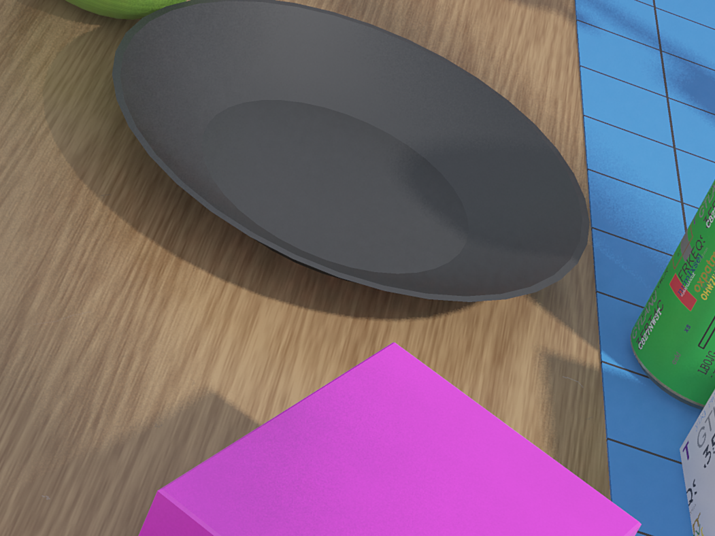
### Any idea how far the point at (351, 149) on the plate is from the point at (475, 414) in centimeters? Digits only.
22.5

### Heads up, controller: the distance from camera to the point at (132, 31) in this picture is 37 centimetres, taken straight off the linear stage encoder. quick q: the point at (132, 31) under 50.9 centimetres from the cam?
yes

